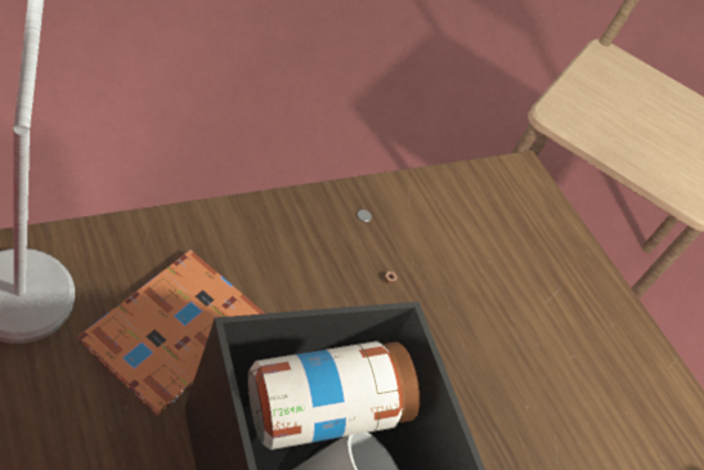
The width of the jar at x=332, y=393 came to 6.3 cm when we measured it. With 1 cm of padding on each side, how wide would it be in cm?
8.3 cm.
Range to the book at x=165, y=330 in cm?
86.6 cm.
